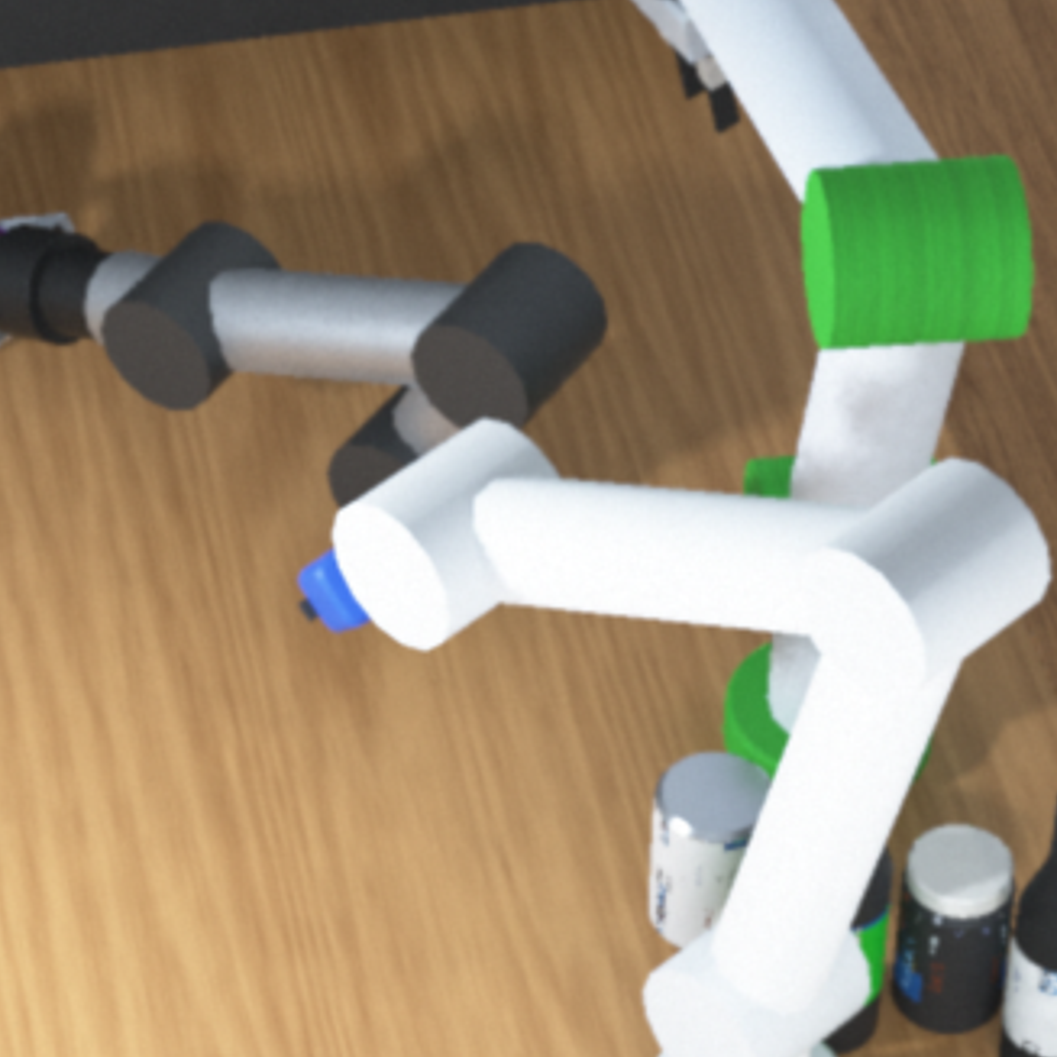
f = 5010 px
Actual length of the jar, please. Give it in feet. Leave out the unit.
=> 0.4
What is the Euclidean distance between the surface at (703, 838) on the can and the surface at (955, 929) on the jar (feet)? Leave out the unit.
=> 0.5
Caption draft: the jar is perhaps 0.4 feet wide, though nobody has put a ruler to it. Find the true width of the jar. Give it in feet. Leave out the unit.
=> 0.2
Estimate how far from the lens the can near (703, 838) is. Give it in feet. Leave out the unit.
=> 9.9
